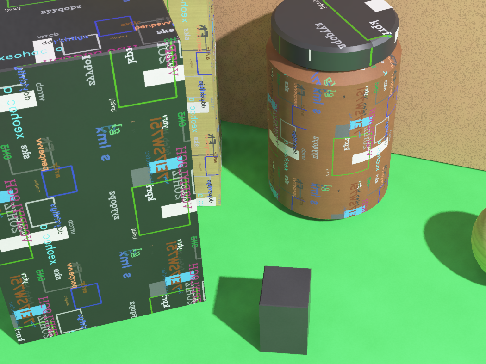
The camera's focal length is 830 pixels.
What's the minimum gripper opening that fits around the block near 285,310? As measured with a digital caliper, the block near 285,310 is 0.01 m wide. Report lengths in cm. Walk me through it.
Real span ~ 1.0 cm (given)
Answer: 1.0 cm
